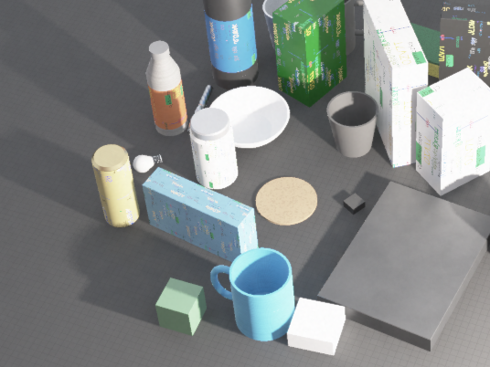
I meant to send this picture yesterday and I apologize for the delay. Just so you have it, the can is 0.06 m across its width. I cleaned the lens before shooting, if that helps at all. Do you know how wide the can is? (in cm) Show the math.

Physical size ≈ 6.0 cm (as stated)
Answer: 6.0 cm
